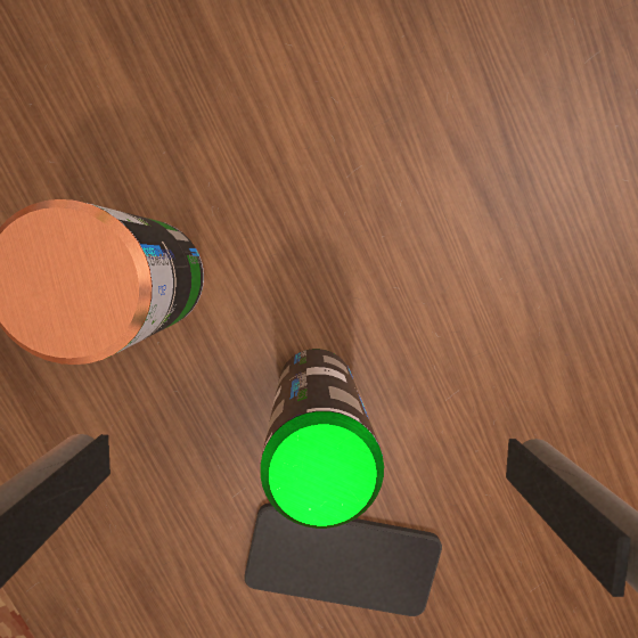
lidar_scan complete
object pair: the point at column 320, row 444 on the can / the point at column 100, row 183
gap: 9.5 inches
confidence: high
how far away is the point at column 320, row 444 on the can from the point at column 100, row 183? 9.5 inches
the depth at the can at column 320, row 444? 7.3 inches
